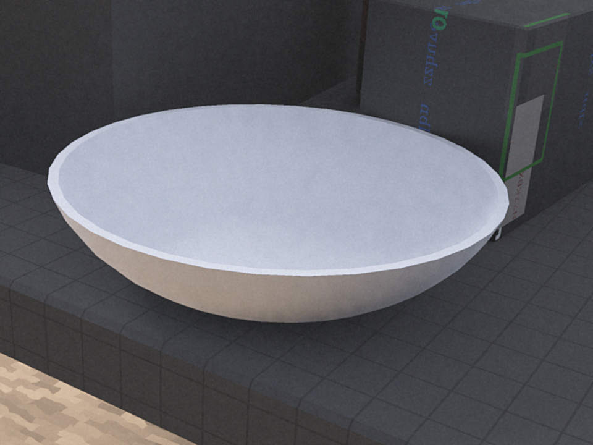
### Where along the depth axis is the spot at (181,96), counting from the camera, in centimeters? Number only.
38

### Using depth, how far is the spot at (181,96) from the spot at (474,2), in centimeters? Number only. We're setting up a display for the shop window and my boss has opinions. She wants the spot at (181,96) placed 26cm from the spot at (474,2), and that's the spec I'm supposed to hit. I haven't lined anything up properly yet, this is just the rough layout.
12.2

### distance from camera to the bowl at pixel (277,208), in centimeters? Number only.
34.1

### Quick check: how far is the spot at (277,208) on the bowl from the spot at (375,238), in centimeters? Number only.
4

